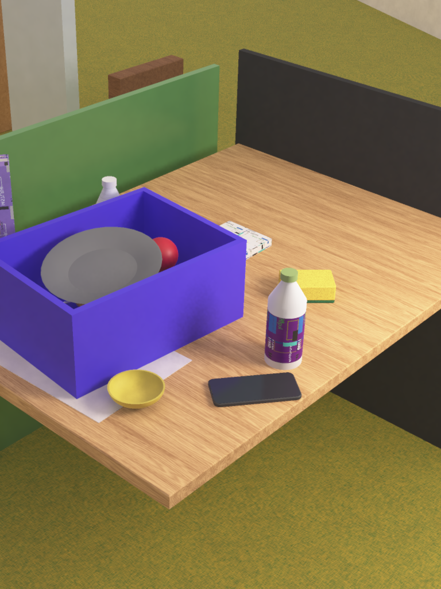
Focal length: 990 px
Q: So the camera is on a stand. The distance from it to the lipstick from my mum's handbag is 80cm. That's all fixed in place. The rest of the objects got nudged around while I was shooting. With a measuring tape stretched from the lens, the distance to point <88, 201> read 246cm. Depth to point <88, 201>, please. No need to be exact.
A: 246cm from the camera.
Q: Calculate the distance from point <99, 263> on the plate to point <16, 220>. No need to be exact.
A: I get 53cm.
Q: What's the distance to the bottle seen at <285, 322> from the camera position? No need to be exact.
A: It's 174cm away.
